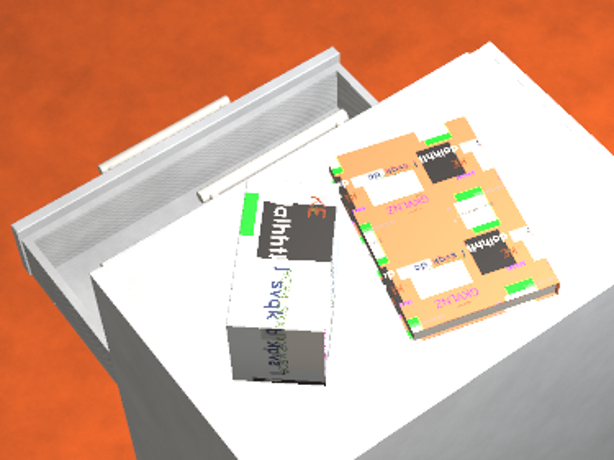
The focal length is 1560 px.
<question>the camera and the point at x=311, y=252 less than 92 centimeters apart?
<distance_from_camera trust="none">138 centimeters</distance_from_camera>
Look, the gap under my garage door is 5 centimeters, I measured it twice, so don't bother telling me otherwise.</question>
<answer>No.</answer>
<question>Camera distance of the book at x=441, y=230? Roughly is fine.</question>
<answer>It's about 120 centimeters away.</answer>
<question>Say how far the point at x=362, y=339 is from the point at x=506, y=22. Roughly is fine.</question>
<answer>About 86 centimeters, straight-line.</answer>
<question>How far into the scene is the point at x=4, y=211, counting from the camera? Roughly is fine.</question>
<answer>Close to 177 centimeters.</answer>
